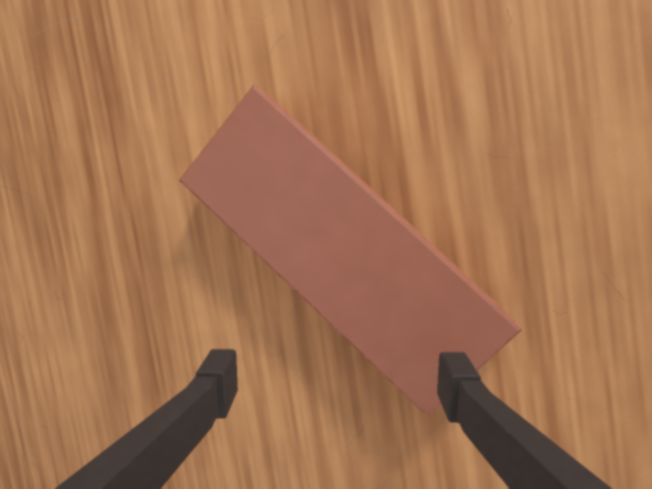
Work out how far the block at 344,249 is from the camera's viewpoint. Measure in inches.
Approx. 5.8 inches.

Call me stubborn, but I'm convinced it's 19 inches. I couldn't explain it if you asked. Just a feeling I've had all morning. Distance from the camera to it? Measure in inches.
Approx. 5.8 inches.

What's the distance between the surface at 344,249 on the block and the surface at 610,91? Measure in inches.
Approx. 4.2 inches.

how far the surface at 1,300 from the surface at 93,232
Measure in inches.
Approx. 2.4 inches.

